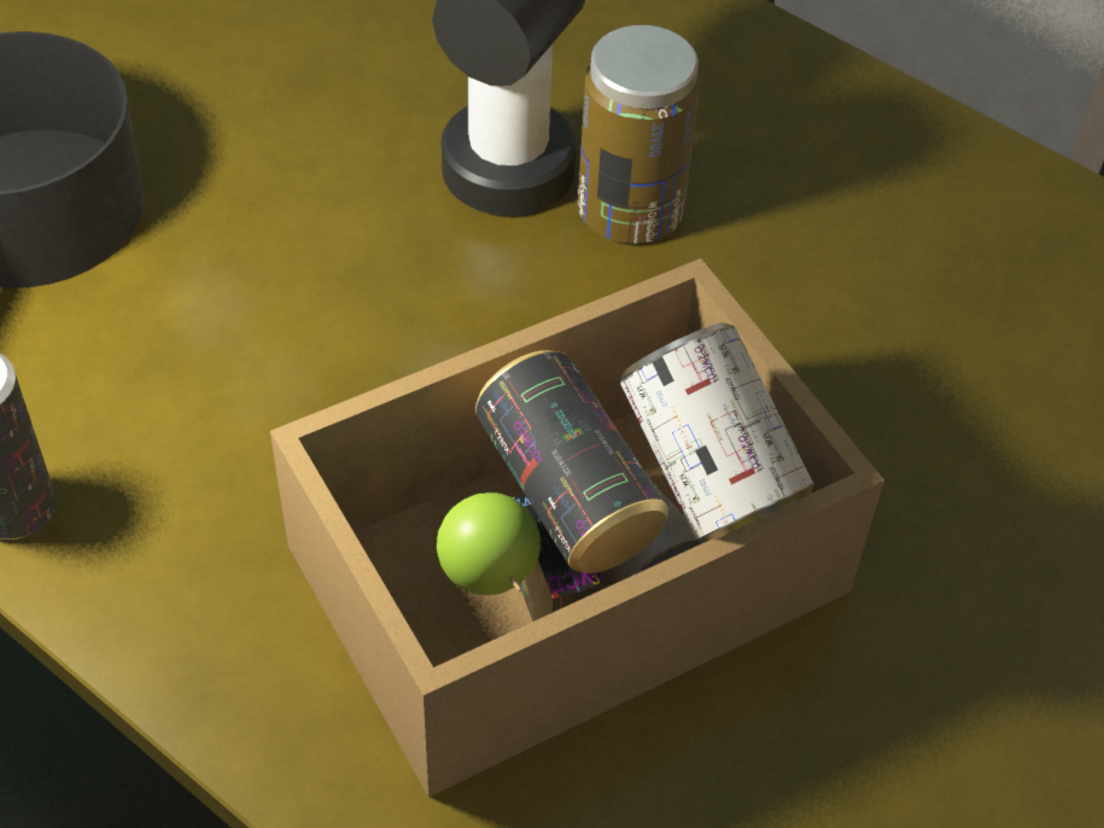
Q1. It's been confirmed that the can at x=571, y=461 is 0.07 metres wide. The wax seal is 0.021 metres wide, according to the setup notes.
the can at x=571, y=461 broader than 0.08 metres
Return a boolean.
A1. false

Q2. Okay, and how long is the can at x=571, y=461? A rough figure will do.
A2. around 0.14 metres

